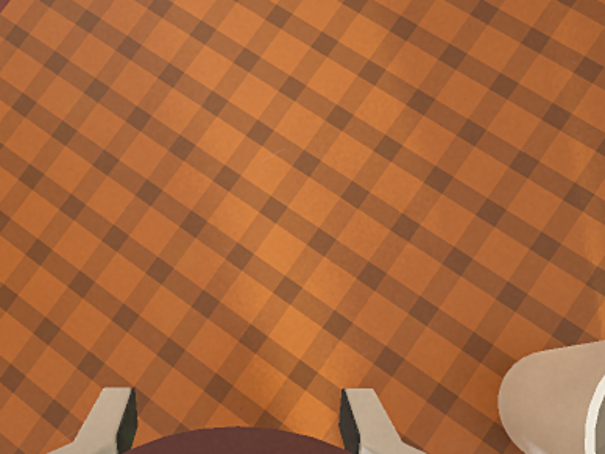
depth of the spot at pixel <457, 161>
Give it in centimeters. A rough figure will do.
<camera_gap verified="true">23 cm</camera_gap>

23 cm

